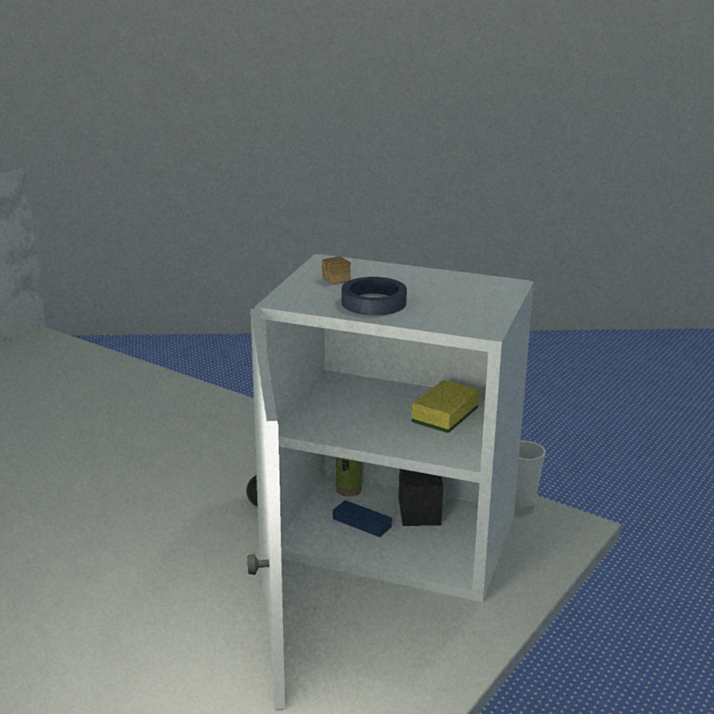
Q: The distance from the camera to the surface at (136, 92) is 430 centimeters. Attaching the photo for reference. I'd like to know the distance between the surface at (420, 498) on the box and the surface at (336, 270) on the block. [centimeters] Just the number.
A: 47
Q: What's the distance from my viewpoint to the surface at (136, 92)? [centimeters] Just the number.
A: 430
